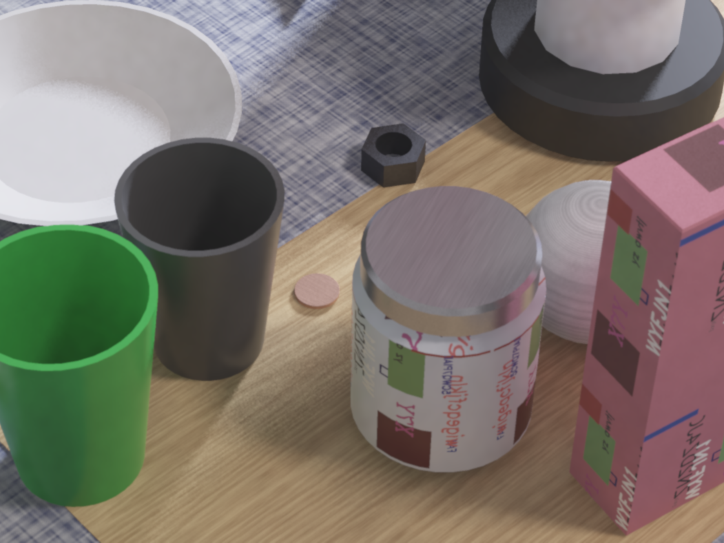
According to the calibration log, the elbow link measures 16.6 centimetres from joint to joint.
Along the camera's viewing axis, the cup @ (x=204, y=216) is 81 centimetres out.
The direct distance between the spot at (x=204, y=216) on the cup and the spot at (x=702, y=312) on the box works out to 22.4 centimetres.
